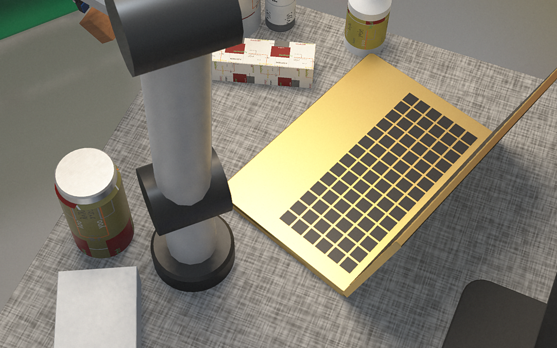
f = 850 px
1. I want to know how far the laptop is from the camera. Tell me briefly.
Depth: 1.081 m.
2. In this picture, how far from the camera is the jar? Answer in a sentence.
That's 0.918 m.
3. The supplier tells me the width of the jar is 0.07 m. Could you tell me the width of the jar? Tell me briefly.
Based on your figure, 0.07 m.
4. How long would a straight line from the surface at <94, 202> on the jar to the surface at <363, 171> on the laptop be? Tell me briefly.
Straight line: 0.348 m.
